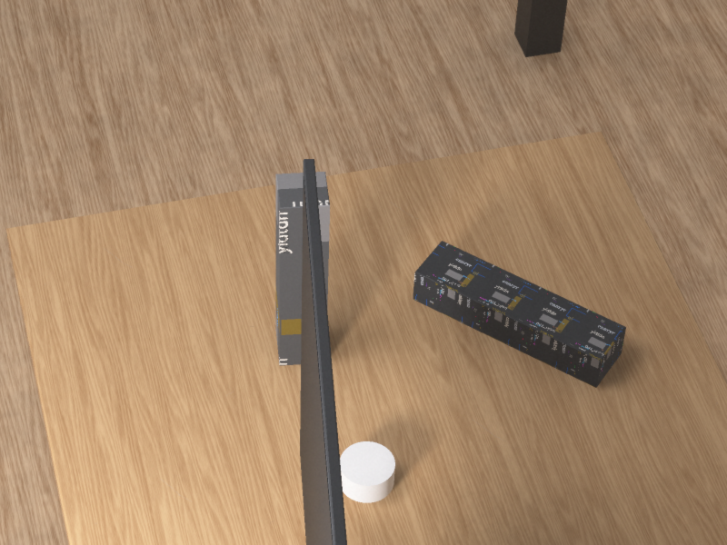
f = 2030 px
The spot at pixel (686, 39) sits 3.5 metres from the camera.
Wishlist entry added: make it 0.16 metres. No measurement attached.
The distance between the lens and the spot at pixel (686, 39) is 3.5 metres.
